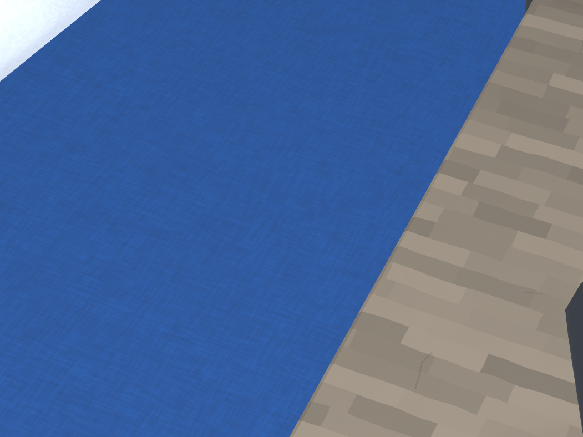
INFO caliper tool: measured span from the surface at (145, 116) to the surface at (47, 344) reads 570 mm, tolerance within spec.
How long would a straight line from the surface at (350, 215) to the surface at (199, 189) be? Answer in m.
0.28
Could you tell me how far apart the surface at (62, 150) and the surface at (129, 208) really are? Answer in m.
0.2
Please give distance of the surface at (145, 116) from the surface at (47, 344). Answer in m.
0.57
